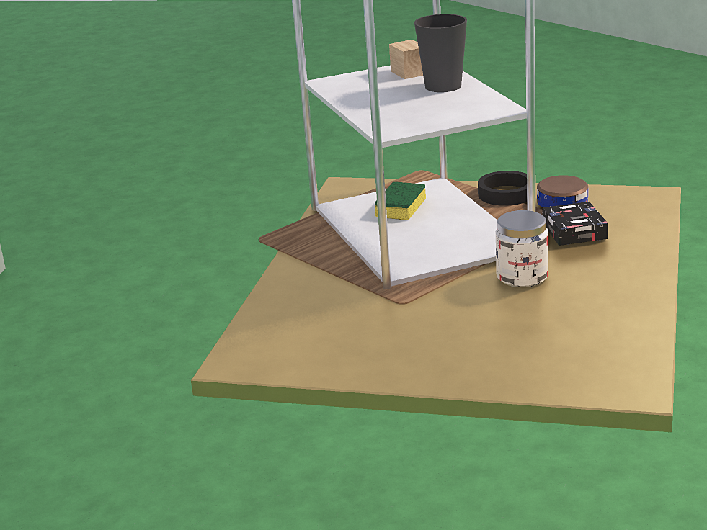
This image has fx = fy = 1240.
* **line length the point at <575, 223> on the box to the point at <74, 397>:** 1.67 meters
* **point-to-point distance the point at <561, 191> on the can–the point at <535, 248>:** 0.27 meters
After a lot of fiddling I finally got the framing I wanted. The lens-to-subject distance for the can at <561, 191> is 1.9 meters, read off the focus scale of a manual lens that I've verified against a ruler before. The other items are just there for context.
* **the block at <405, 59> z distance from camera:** 1.85 meters
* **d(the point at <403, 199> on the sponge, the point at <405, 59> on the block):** 0.22 meters
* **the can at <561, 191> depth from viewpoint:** 1.9 meters
